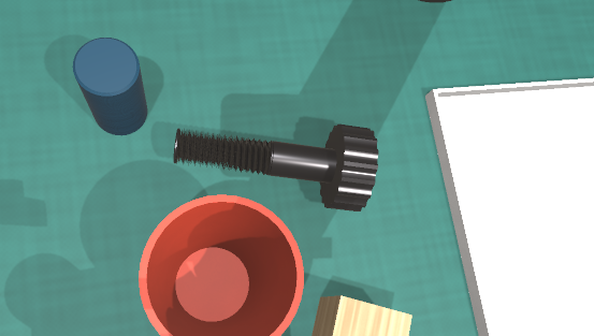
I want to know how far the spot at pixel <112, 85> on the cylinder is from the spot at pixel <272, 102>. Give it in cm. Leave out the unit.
10.7
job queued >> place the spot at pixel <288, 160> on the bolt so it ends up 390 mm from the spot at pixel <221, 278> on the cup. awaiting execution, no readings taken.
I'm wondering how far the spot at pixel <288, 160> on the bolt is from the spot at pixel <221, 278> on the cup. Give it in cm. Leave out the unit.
7.5
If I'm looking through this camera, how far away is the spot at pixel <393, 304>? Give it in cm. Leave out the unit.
28.7
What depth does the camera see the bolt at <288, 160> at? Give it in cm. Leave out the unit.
26.2
